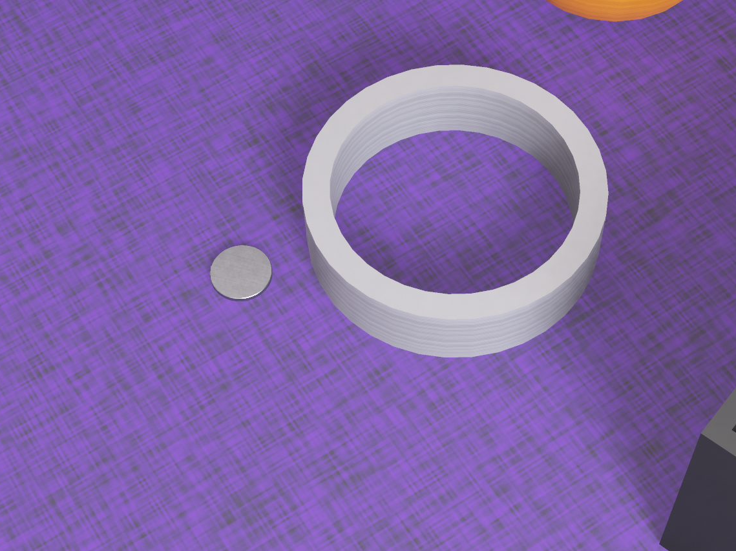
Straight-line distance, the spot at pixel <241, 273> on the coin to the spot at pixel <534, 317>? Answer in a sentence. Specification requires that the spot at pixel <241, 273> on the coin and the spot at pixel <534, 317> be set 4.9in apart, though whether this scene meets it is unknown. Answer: It's about 3.7in.
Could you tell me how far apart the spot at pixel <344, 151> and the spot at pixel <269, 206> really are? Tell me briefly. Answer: Looks like 1.3in.
